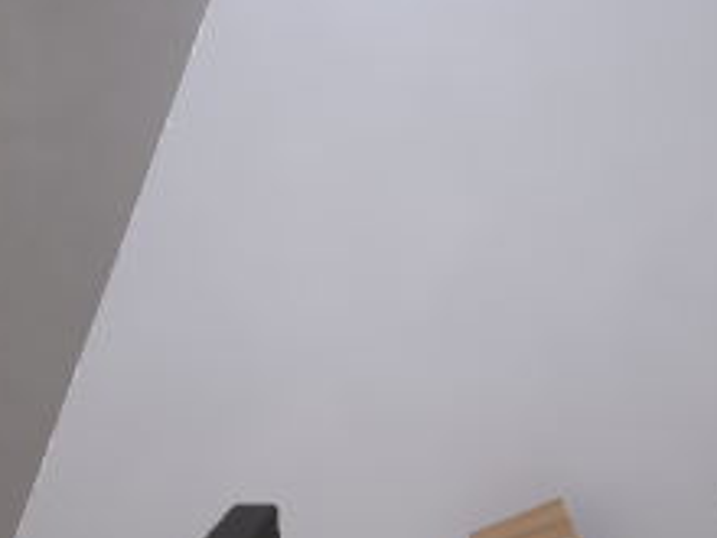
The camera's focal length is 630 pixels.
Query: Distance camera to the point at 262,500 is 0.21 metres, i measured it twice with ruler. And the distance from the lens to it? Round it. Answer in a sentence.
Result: Along the camera's viewing axis, the point at 262,500 is 0.21 metres out.
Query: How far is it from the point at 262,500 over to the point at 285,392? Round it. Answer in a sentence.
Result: The vector from the point at 262,500 to the point at 285,392 has a length of 0.04 metres.
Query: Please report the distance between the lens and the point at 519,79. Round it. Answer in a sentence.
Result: The point at 519,79 has a depth from the camera of 0.2 metres.
